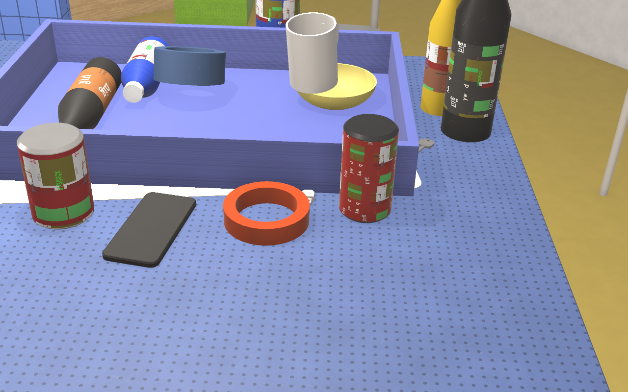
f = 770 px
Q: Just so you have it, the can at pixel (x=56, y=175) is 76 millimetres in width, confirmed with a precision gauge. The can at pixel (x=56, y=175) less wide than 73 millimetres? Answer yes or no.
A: no
